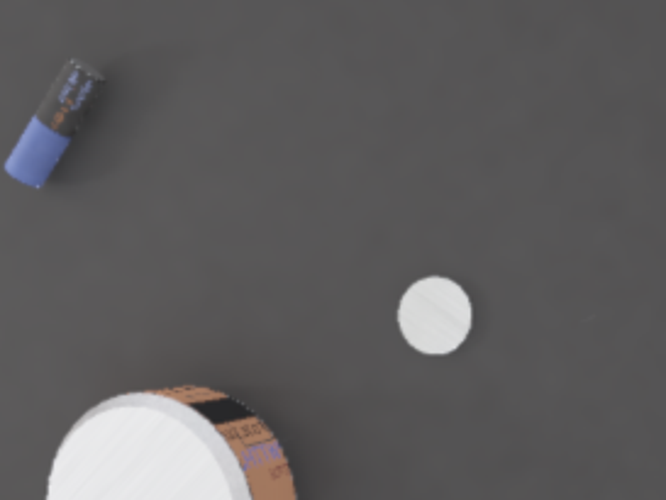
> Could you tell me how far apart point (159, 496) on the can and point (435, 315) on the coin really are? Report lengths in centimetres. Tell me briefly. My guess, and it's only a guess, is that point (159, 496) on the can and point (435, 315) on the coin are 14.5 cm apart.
I get 10.8 cm.
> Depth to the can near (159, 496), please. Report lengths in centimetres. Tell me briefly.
Roughly 25.2 cm from the viewpoint.
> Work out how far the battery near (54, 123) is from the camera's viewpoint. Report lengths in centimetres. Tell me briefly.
About 31.3 cm.
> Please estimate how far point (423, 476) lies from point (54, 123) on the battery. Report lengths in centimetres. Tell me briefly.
Close to 19.1 cm.
